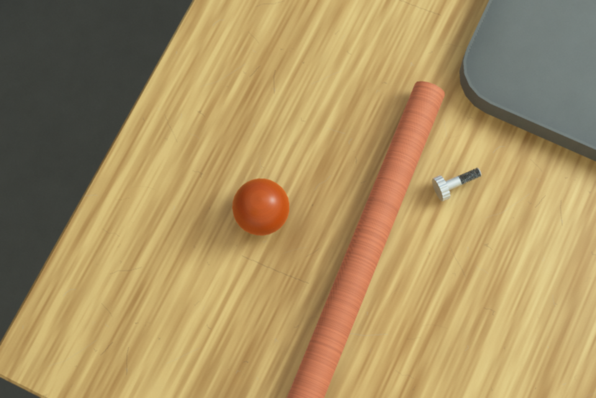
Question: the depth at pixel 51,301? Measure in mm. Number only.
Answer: 822

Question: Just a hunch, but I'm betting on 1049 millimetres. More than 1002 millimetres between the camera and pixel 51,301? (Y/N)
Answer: N

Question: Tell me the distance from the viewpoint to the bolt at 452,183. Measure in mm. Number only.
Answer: 836

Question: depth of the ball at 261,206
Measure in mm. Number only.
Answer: 800

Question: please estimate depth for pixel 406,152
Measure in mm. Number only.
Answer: 830

